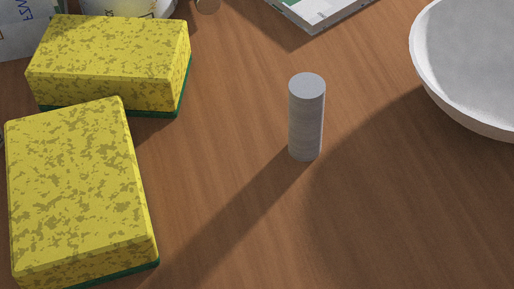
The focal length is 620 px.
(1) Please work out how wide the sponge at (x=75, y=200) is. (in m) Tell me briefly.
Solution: roughly 0.069 meters
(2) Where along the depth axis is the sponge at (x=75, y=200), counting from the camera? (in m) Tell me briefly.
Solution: Its depth is about 0.329 meters.
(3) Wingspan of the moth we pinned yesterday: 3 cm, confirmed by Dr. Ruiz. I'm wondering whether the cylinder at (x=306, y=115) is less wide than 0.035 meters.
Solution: yes
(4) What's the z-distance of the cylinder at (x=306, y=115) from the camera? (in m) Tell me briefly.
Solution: Its depth is about 0.354 meters.
